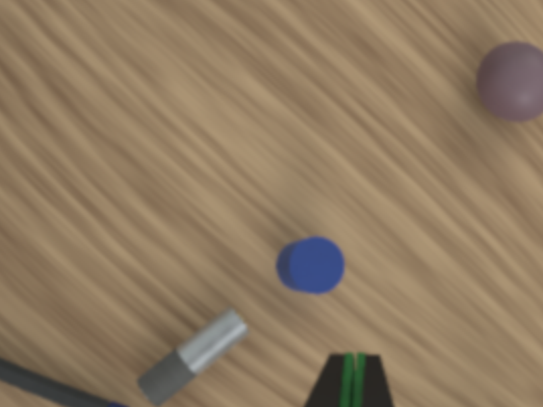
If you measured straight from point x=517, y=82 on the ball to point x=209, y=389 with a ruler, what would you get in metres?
0.197 m
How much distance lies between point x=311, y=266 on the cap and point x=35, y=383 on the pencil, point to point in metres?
0.123 m
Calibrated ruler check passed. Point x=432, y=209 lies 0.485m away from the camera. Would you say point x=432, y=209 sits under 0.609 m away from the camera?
yes
